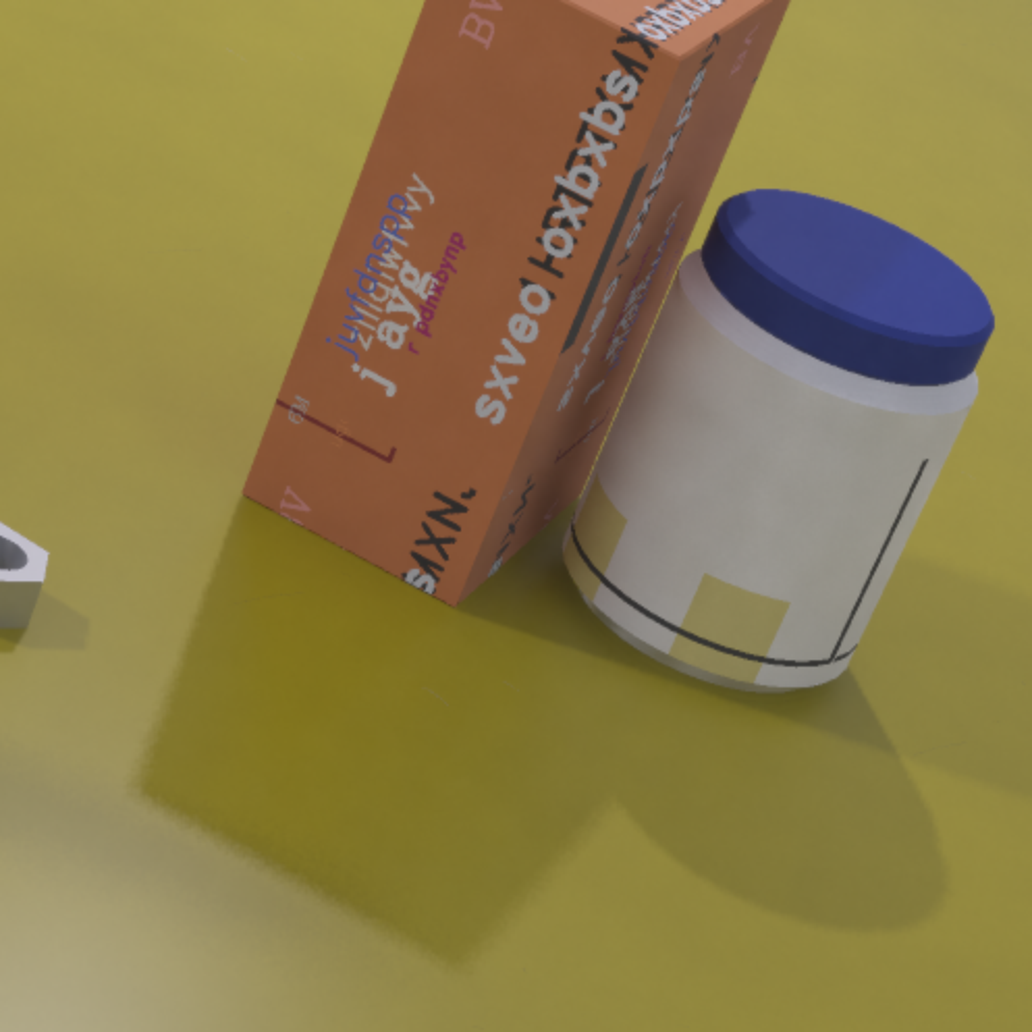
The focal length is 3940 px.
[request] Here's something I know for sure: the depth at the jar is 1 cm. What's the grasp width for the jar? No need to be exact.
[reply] Around 0.08 metres.
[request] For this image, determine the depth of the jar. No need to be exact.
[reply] Roughly 1 metre. The 1 cm figure must have the wrong number or unit.
